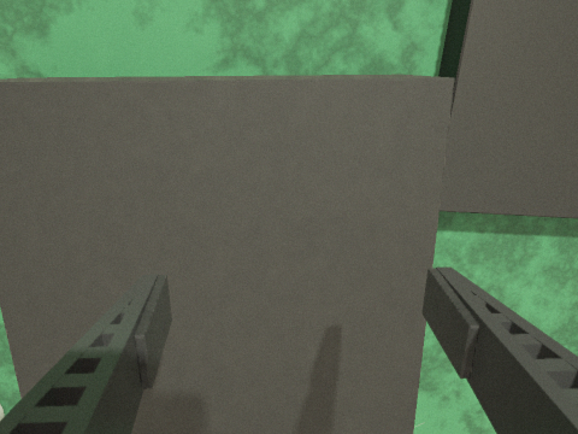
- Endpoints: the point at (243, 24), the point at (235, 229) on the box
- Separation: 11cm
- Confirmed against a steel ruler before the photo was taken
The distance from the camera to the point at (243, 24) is 23cm.
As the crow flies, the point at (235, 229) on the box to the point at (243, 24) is 11cm.
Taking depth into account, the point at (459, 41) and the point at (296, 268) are 14cm apart.
